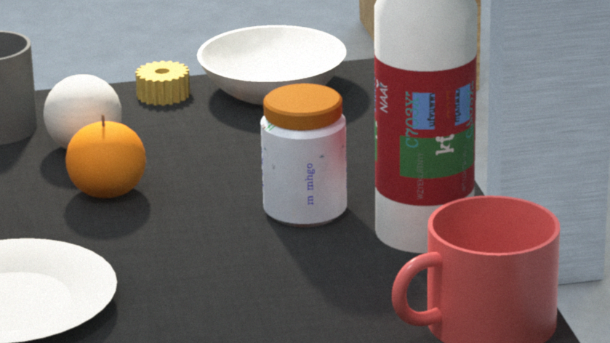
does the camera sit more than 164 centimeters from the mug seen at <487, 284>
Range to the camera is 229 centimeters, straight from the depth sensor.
Yes.
